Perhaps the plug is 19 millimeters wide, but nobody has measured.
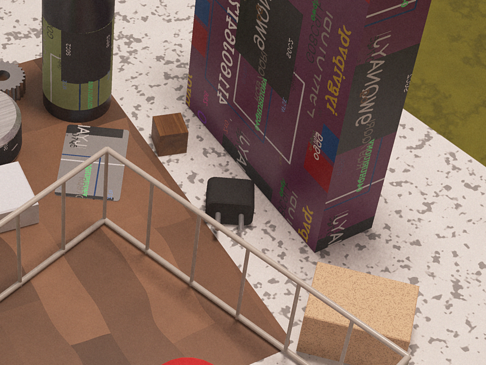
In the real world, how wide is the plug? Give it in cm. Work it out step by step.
Distance ≈ 101.6 cm
Opposite edges: (205, 202), (254, 206)
Size in the image = √((254 - 205)² + (206 - 202)²) = 49 px
Focal length ≈ 1260 px
Physical size = distance · size in the image / focal length = 101.6 · 49 / 1260 = 4.0 cm
